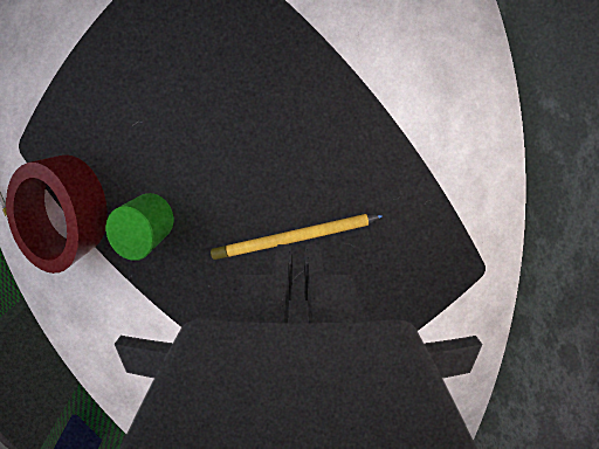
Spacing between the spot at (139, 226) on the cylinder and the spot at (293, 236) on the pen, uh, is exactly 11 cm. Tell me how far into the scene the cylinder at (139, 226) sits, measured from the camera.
17.3 cm.
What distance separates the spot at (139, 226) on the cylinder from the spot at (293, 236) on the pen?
You said it's 11 cm.
